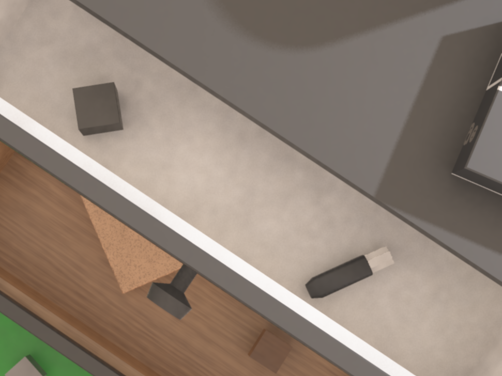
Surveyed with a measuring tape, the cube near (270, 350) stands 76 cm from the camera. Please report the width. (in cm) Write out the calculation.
Depth = 76.0 cm (given)
Endpoints: (255, 341), (284, 360)
Apparent size = √((284 − 255)² + (360 − 341)²) = 35 px
Focal length ≈ 940 px
Physical size = depth × apparent size / focal length = 76.0 × 35 / 940 = 2.8 cm
